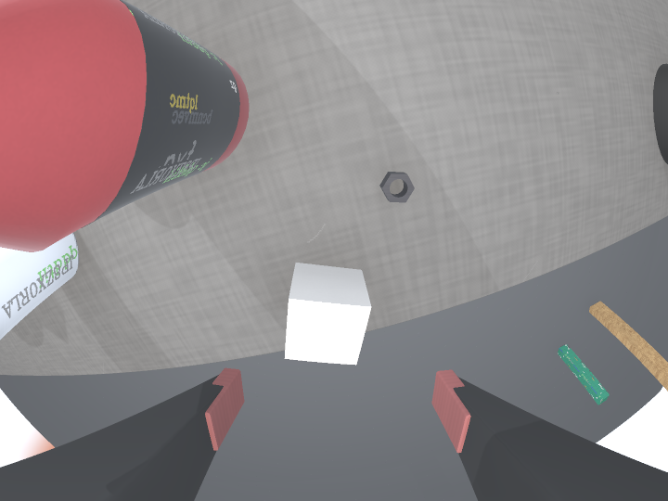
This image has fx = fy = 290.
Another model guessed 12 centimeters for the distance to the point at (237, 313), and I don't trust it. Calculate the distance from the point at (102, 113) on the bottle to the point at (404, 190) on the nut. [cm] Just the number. 11.8
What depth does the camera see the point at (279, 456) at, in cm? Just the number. 157.7
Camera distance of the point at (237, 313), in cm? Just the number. 15.5
